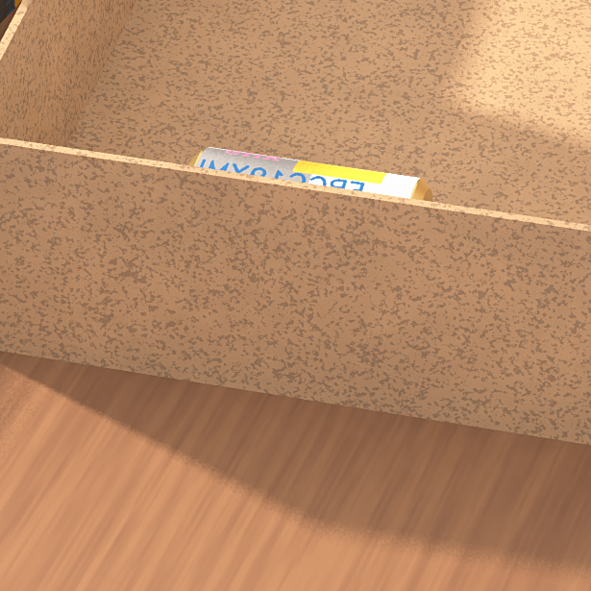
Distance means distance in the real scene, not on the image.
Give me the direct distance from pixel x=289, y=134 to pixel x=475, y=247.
0.25 meters

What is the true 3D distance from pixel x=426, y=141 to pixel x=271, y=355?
0.21 meters

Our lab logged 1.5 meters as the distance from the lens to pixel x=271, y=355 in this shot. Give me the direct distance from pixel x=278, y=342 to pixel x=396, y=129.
0.23 meters

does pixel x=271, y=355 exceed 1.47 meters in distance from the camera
Yes

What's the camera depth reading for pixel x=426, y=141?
1.67 meters

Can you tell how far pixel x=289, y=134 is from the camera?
1.68 meters

